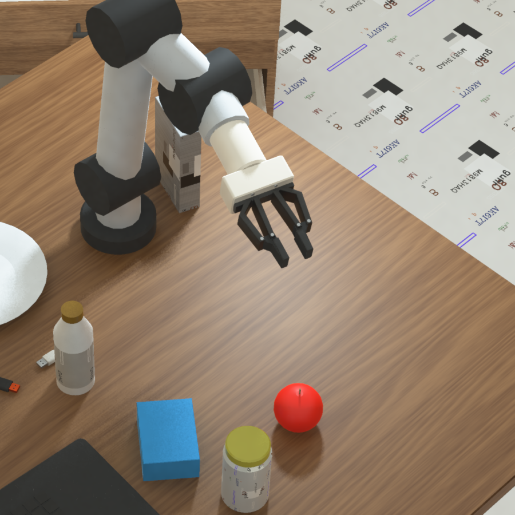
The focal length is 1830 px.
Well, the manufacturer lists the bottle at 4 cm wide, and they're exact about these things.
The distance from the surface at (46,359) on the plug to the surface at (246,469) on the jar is 29 cm.
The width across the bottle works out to 4 cm.
